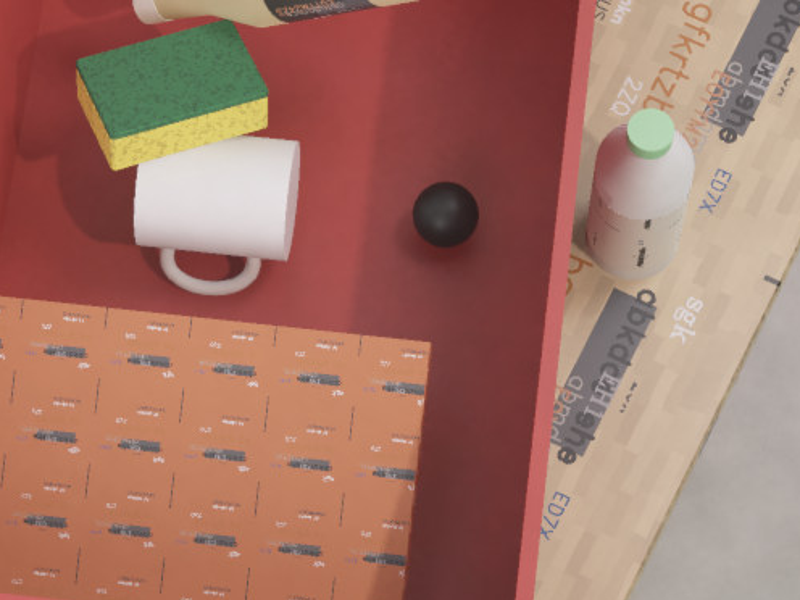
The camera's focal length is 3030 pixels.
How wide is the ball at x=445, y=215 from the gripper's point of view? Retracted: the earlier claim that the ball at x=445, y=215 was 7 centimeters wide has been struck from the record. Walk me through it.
Distance from the camera ~ 206.1 cm
Opposite edges: (422, 237), (468, 191)
Apparent size = sqrt((468 - 422)**2 + (237 - 191)**2) = 65 px
Physical size = distance from the camera * apparent size / focal length = 206.1 * 65 / 3030 = 4.4 cm
